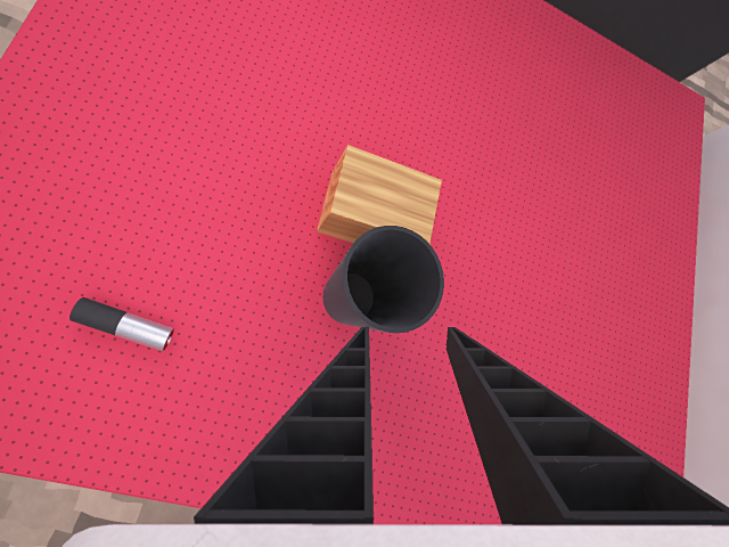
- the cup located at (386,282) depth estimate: 33.1 cm
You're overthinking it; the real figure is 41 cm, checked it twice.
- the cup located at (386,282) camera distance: 41 cm
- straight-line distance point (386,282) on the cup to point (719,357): 61.9 cm
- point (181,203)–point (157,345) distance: 14.4 cm
